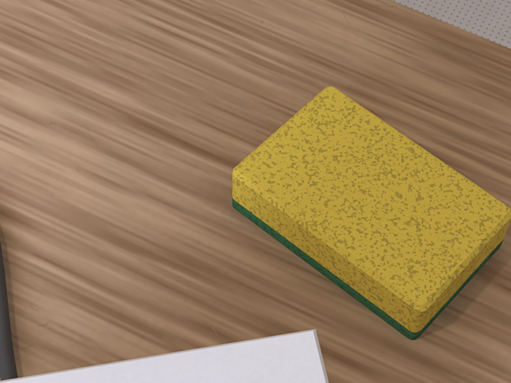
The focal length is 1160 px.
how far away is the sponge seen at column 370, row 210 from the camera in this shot It's roughly 50.9 cm from the lens.
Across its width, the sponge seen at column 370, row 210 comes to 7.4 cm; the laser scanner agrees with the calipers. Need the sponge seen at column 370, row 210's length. It's 11.1 cm long.
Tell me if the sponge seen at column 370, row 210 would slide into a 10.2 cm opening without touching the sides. yes
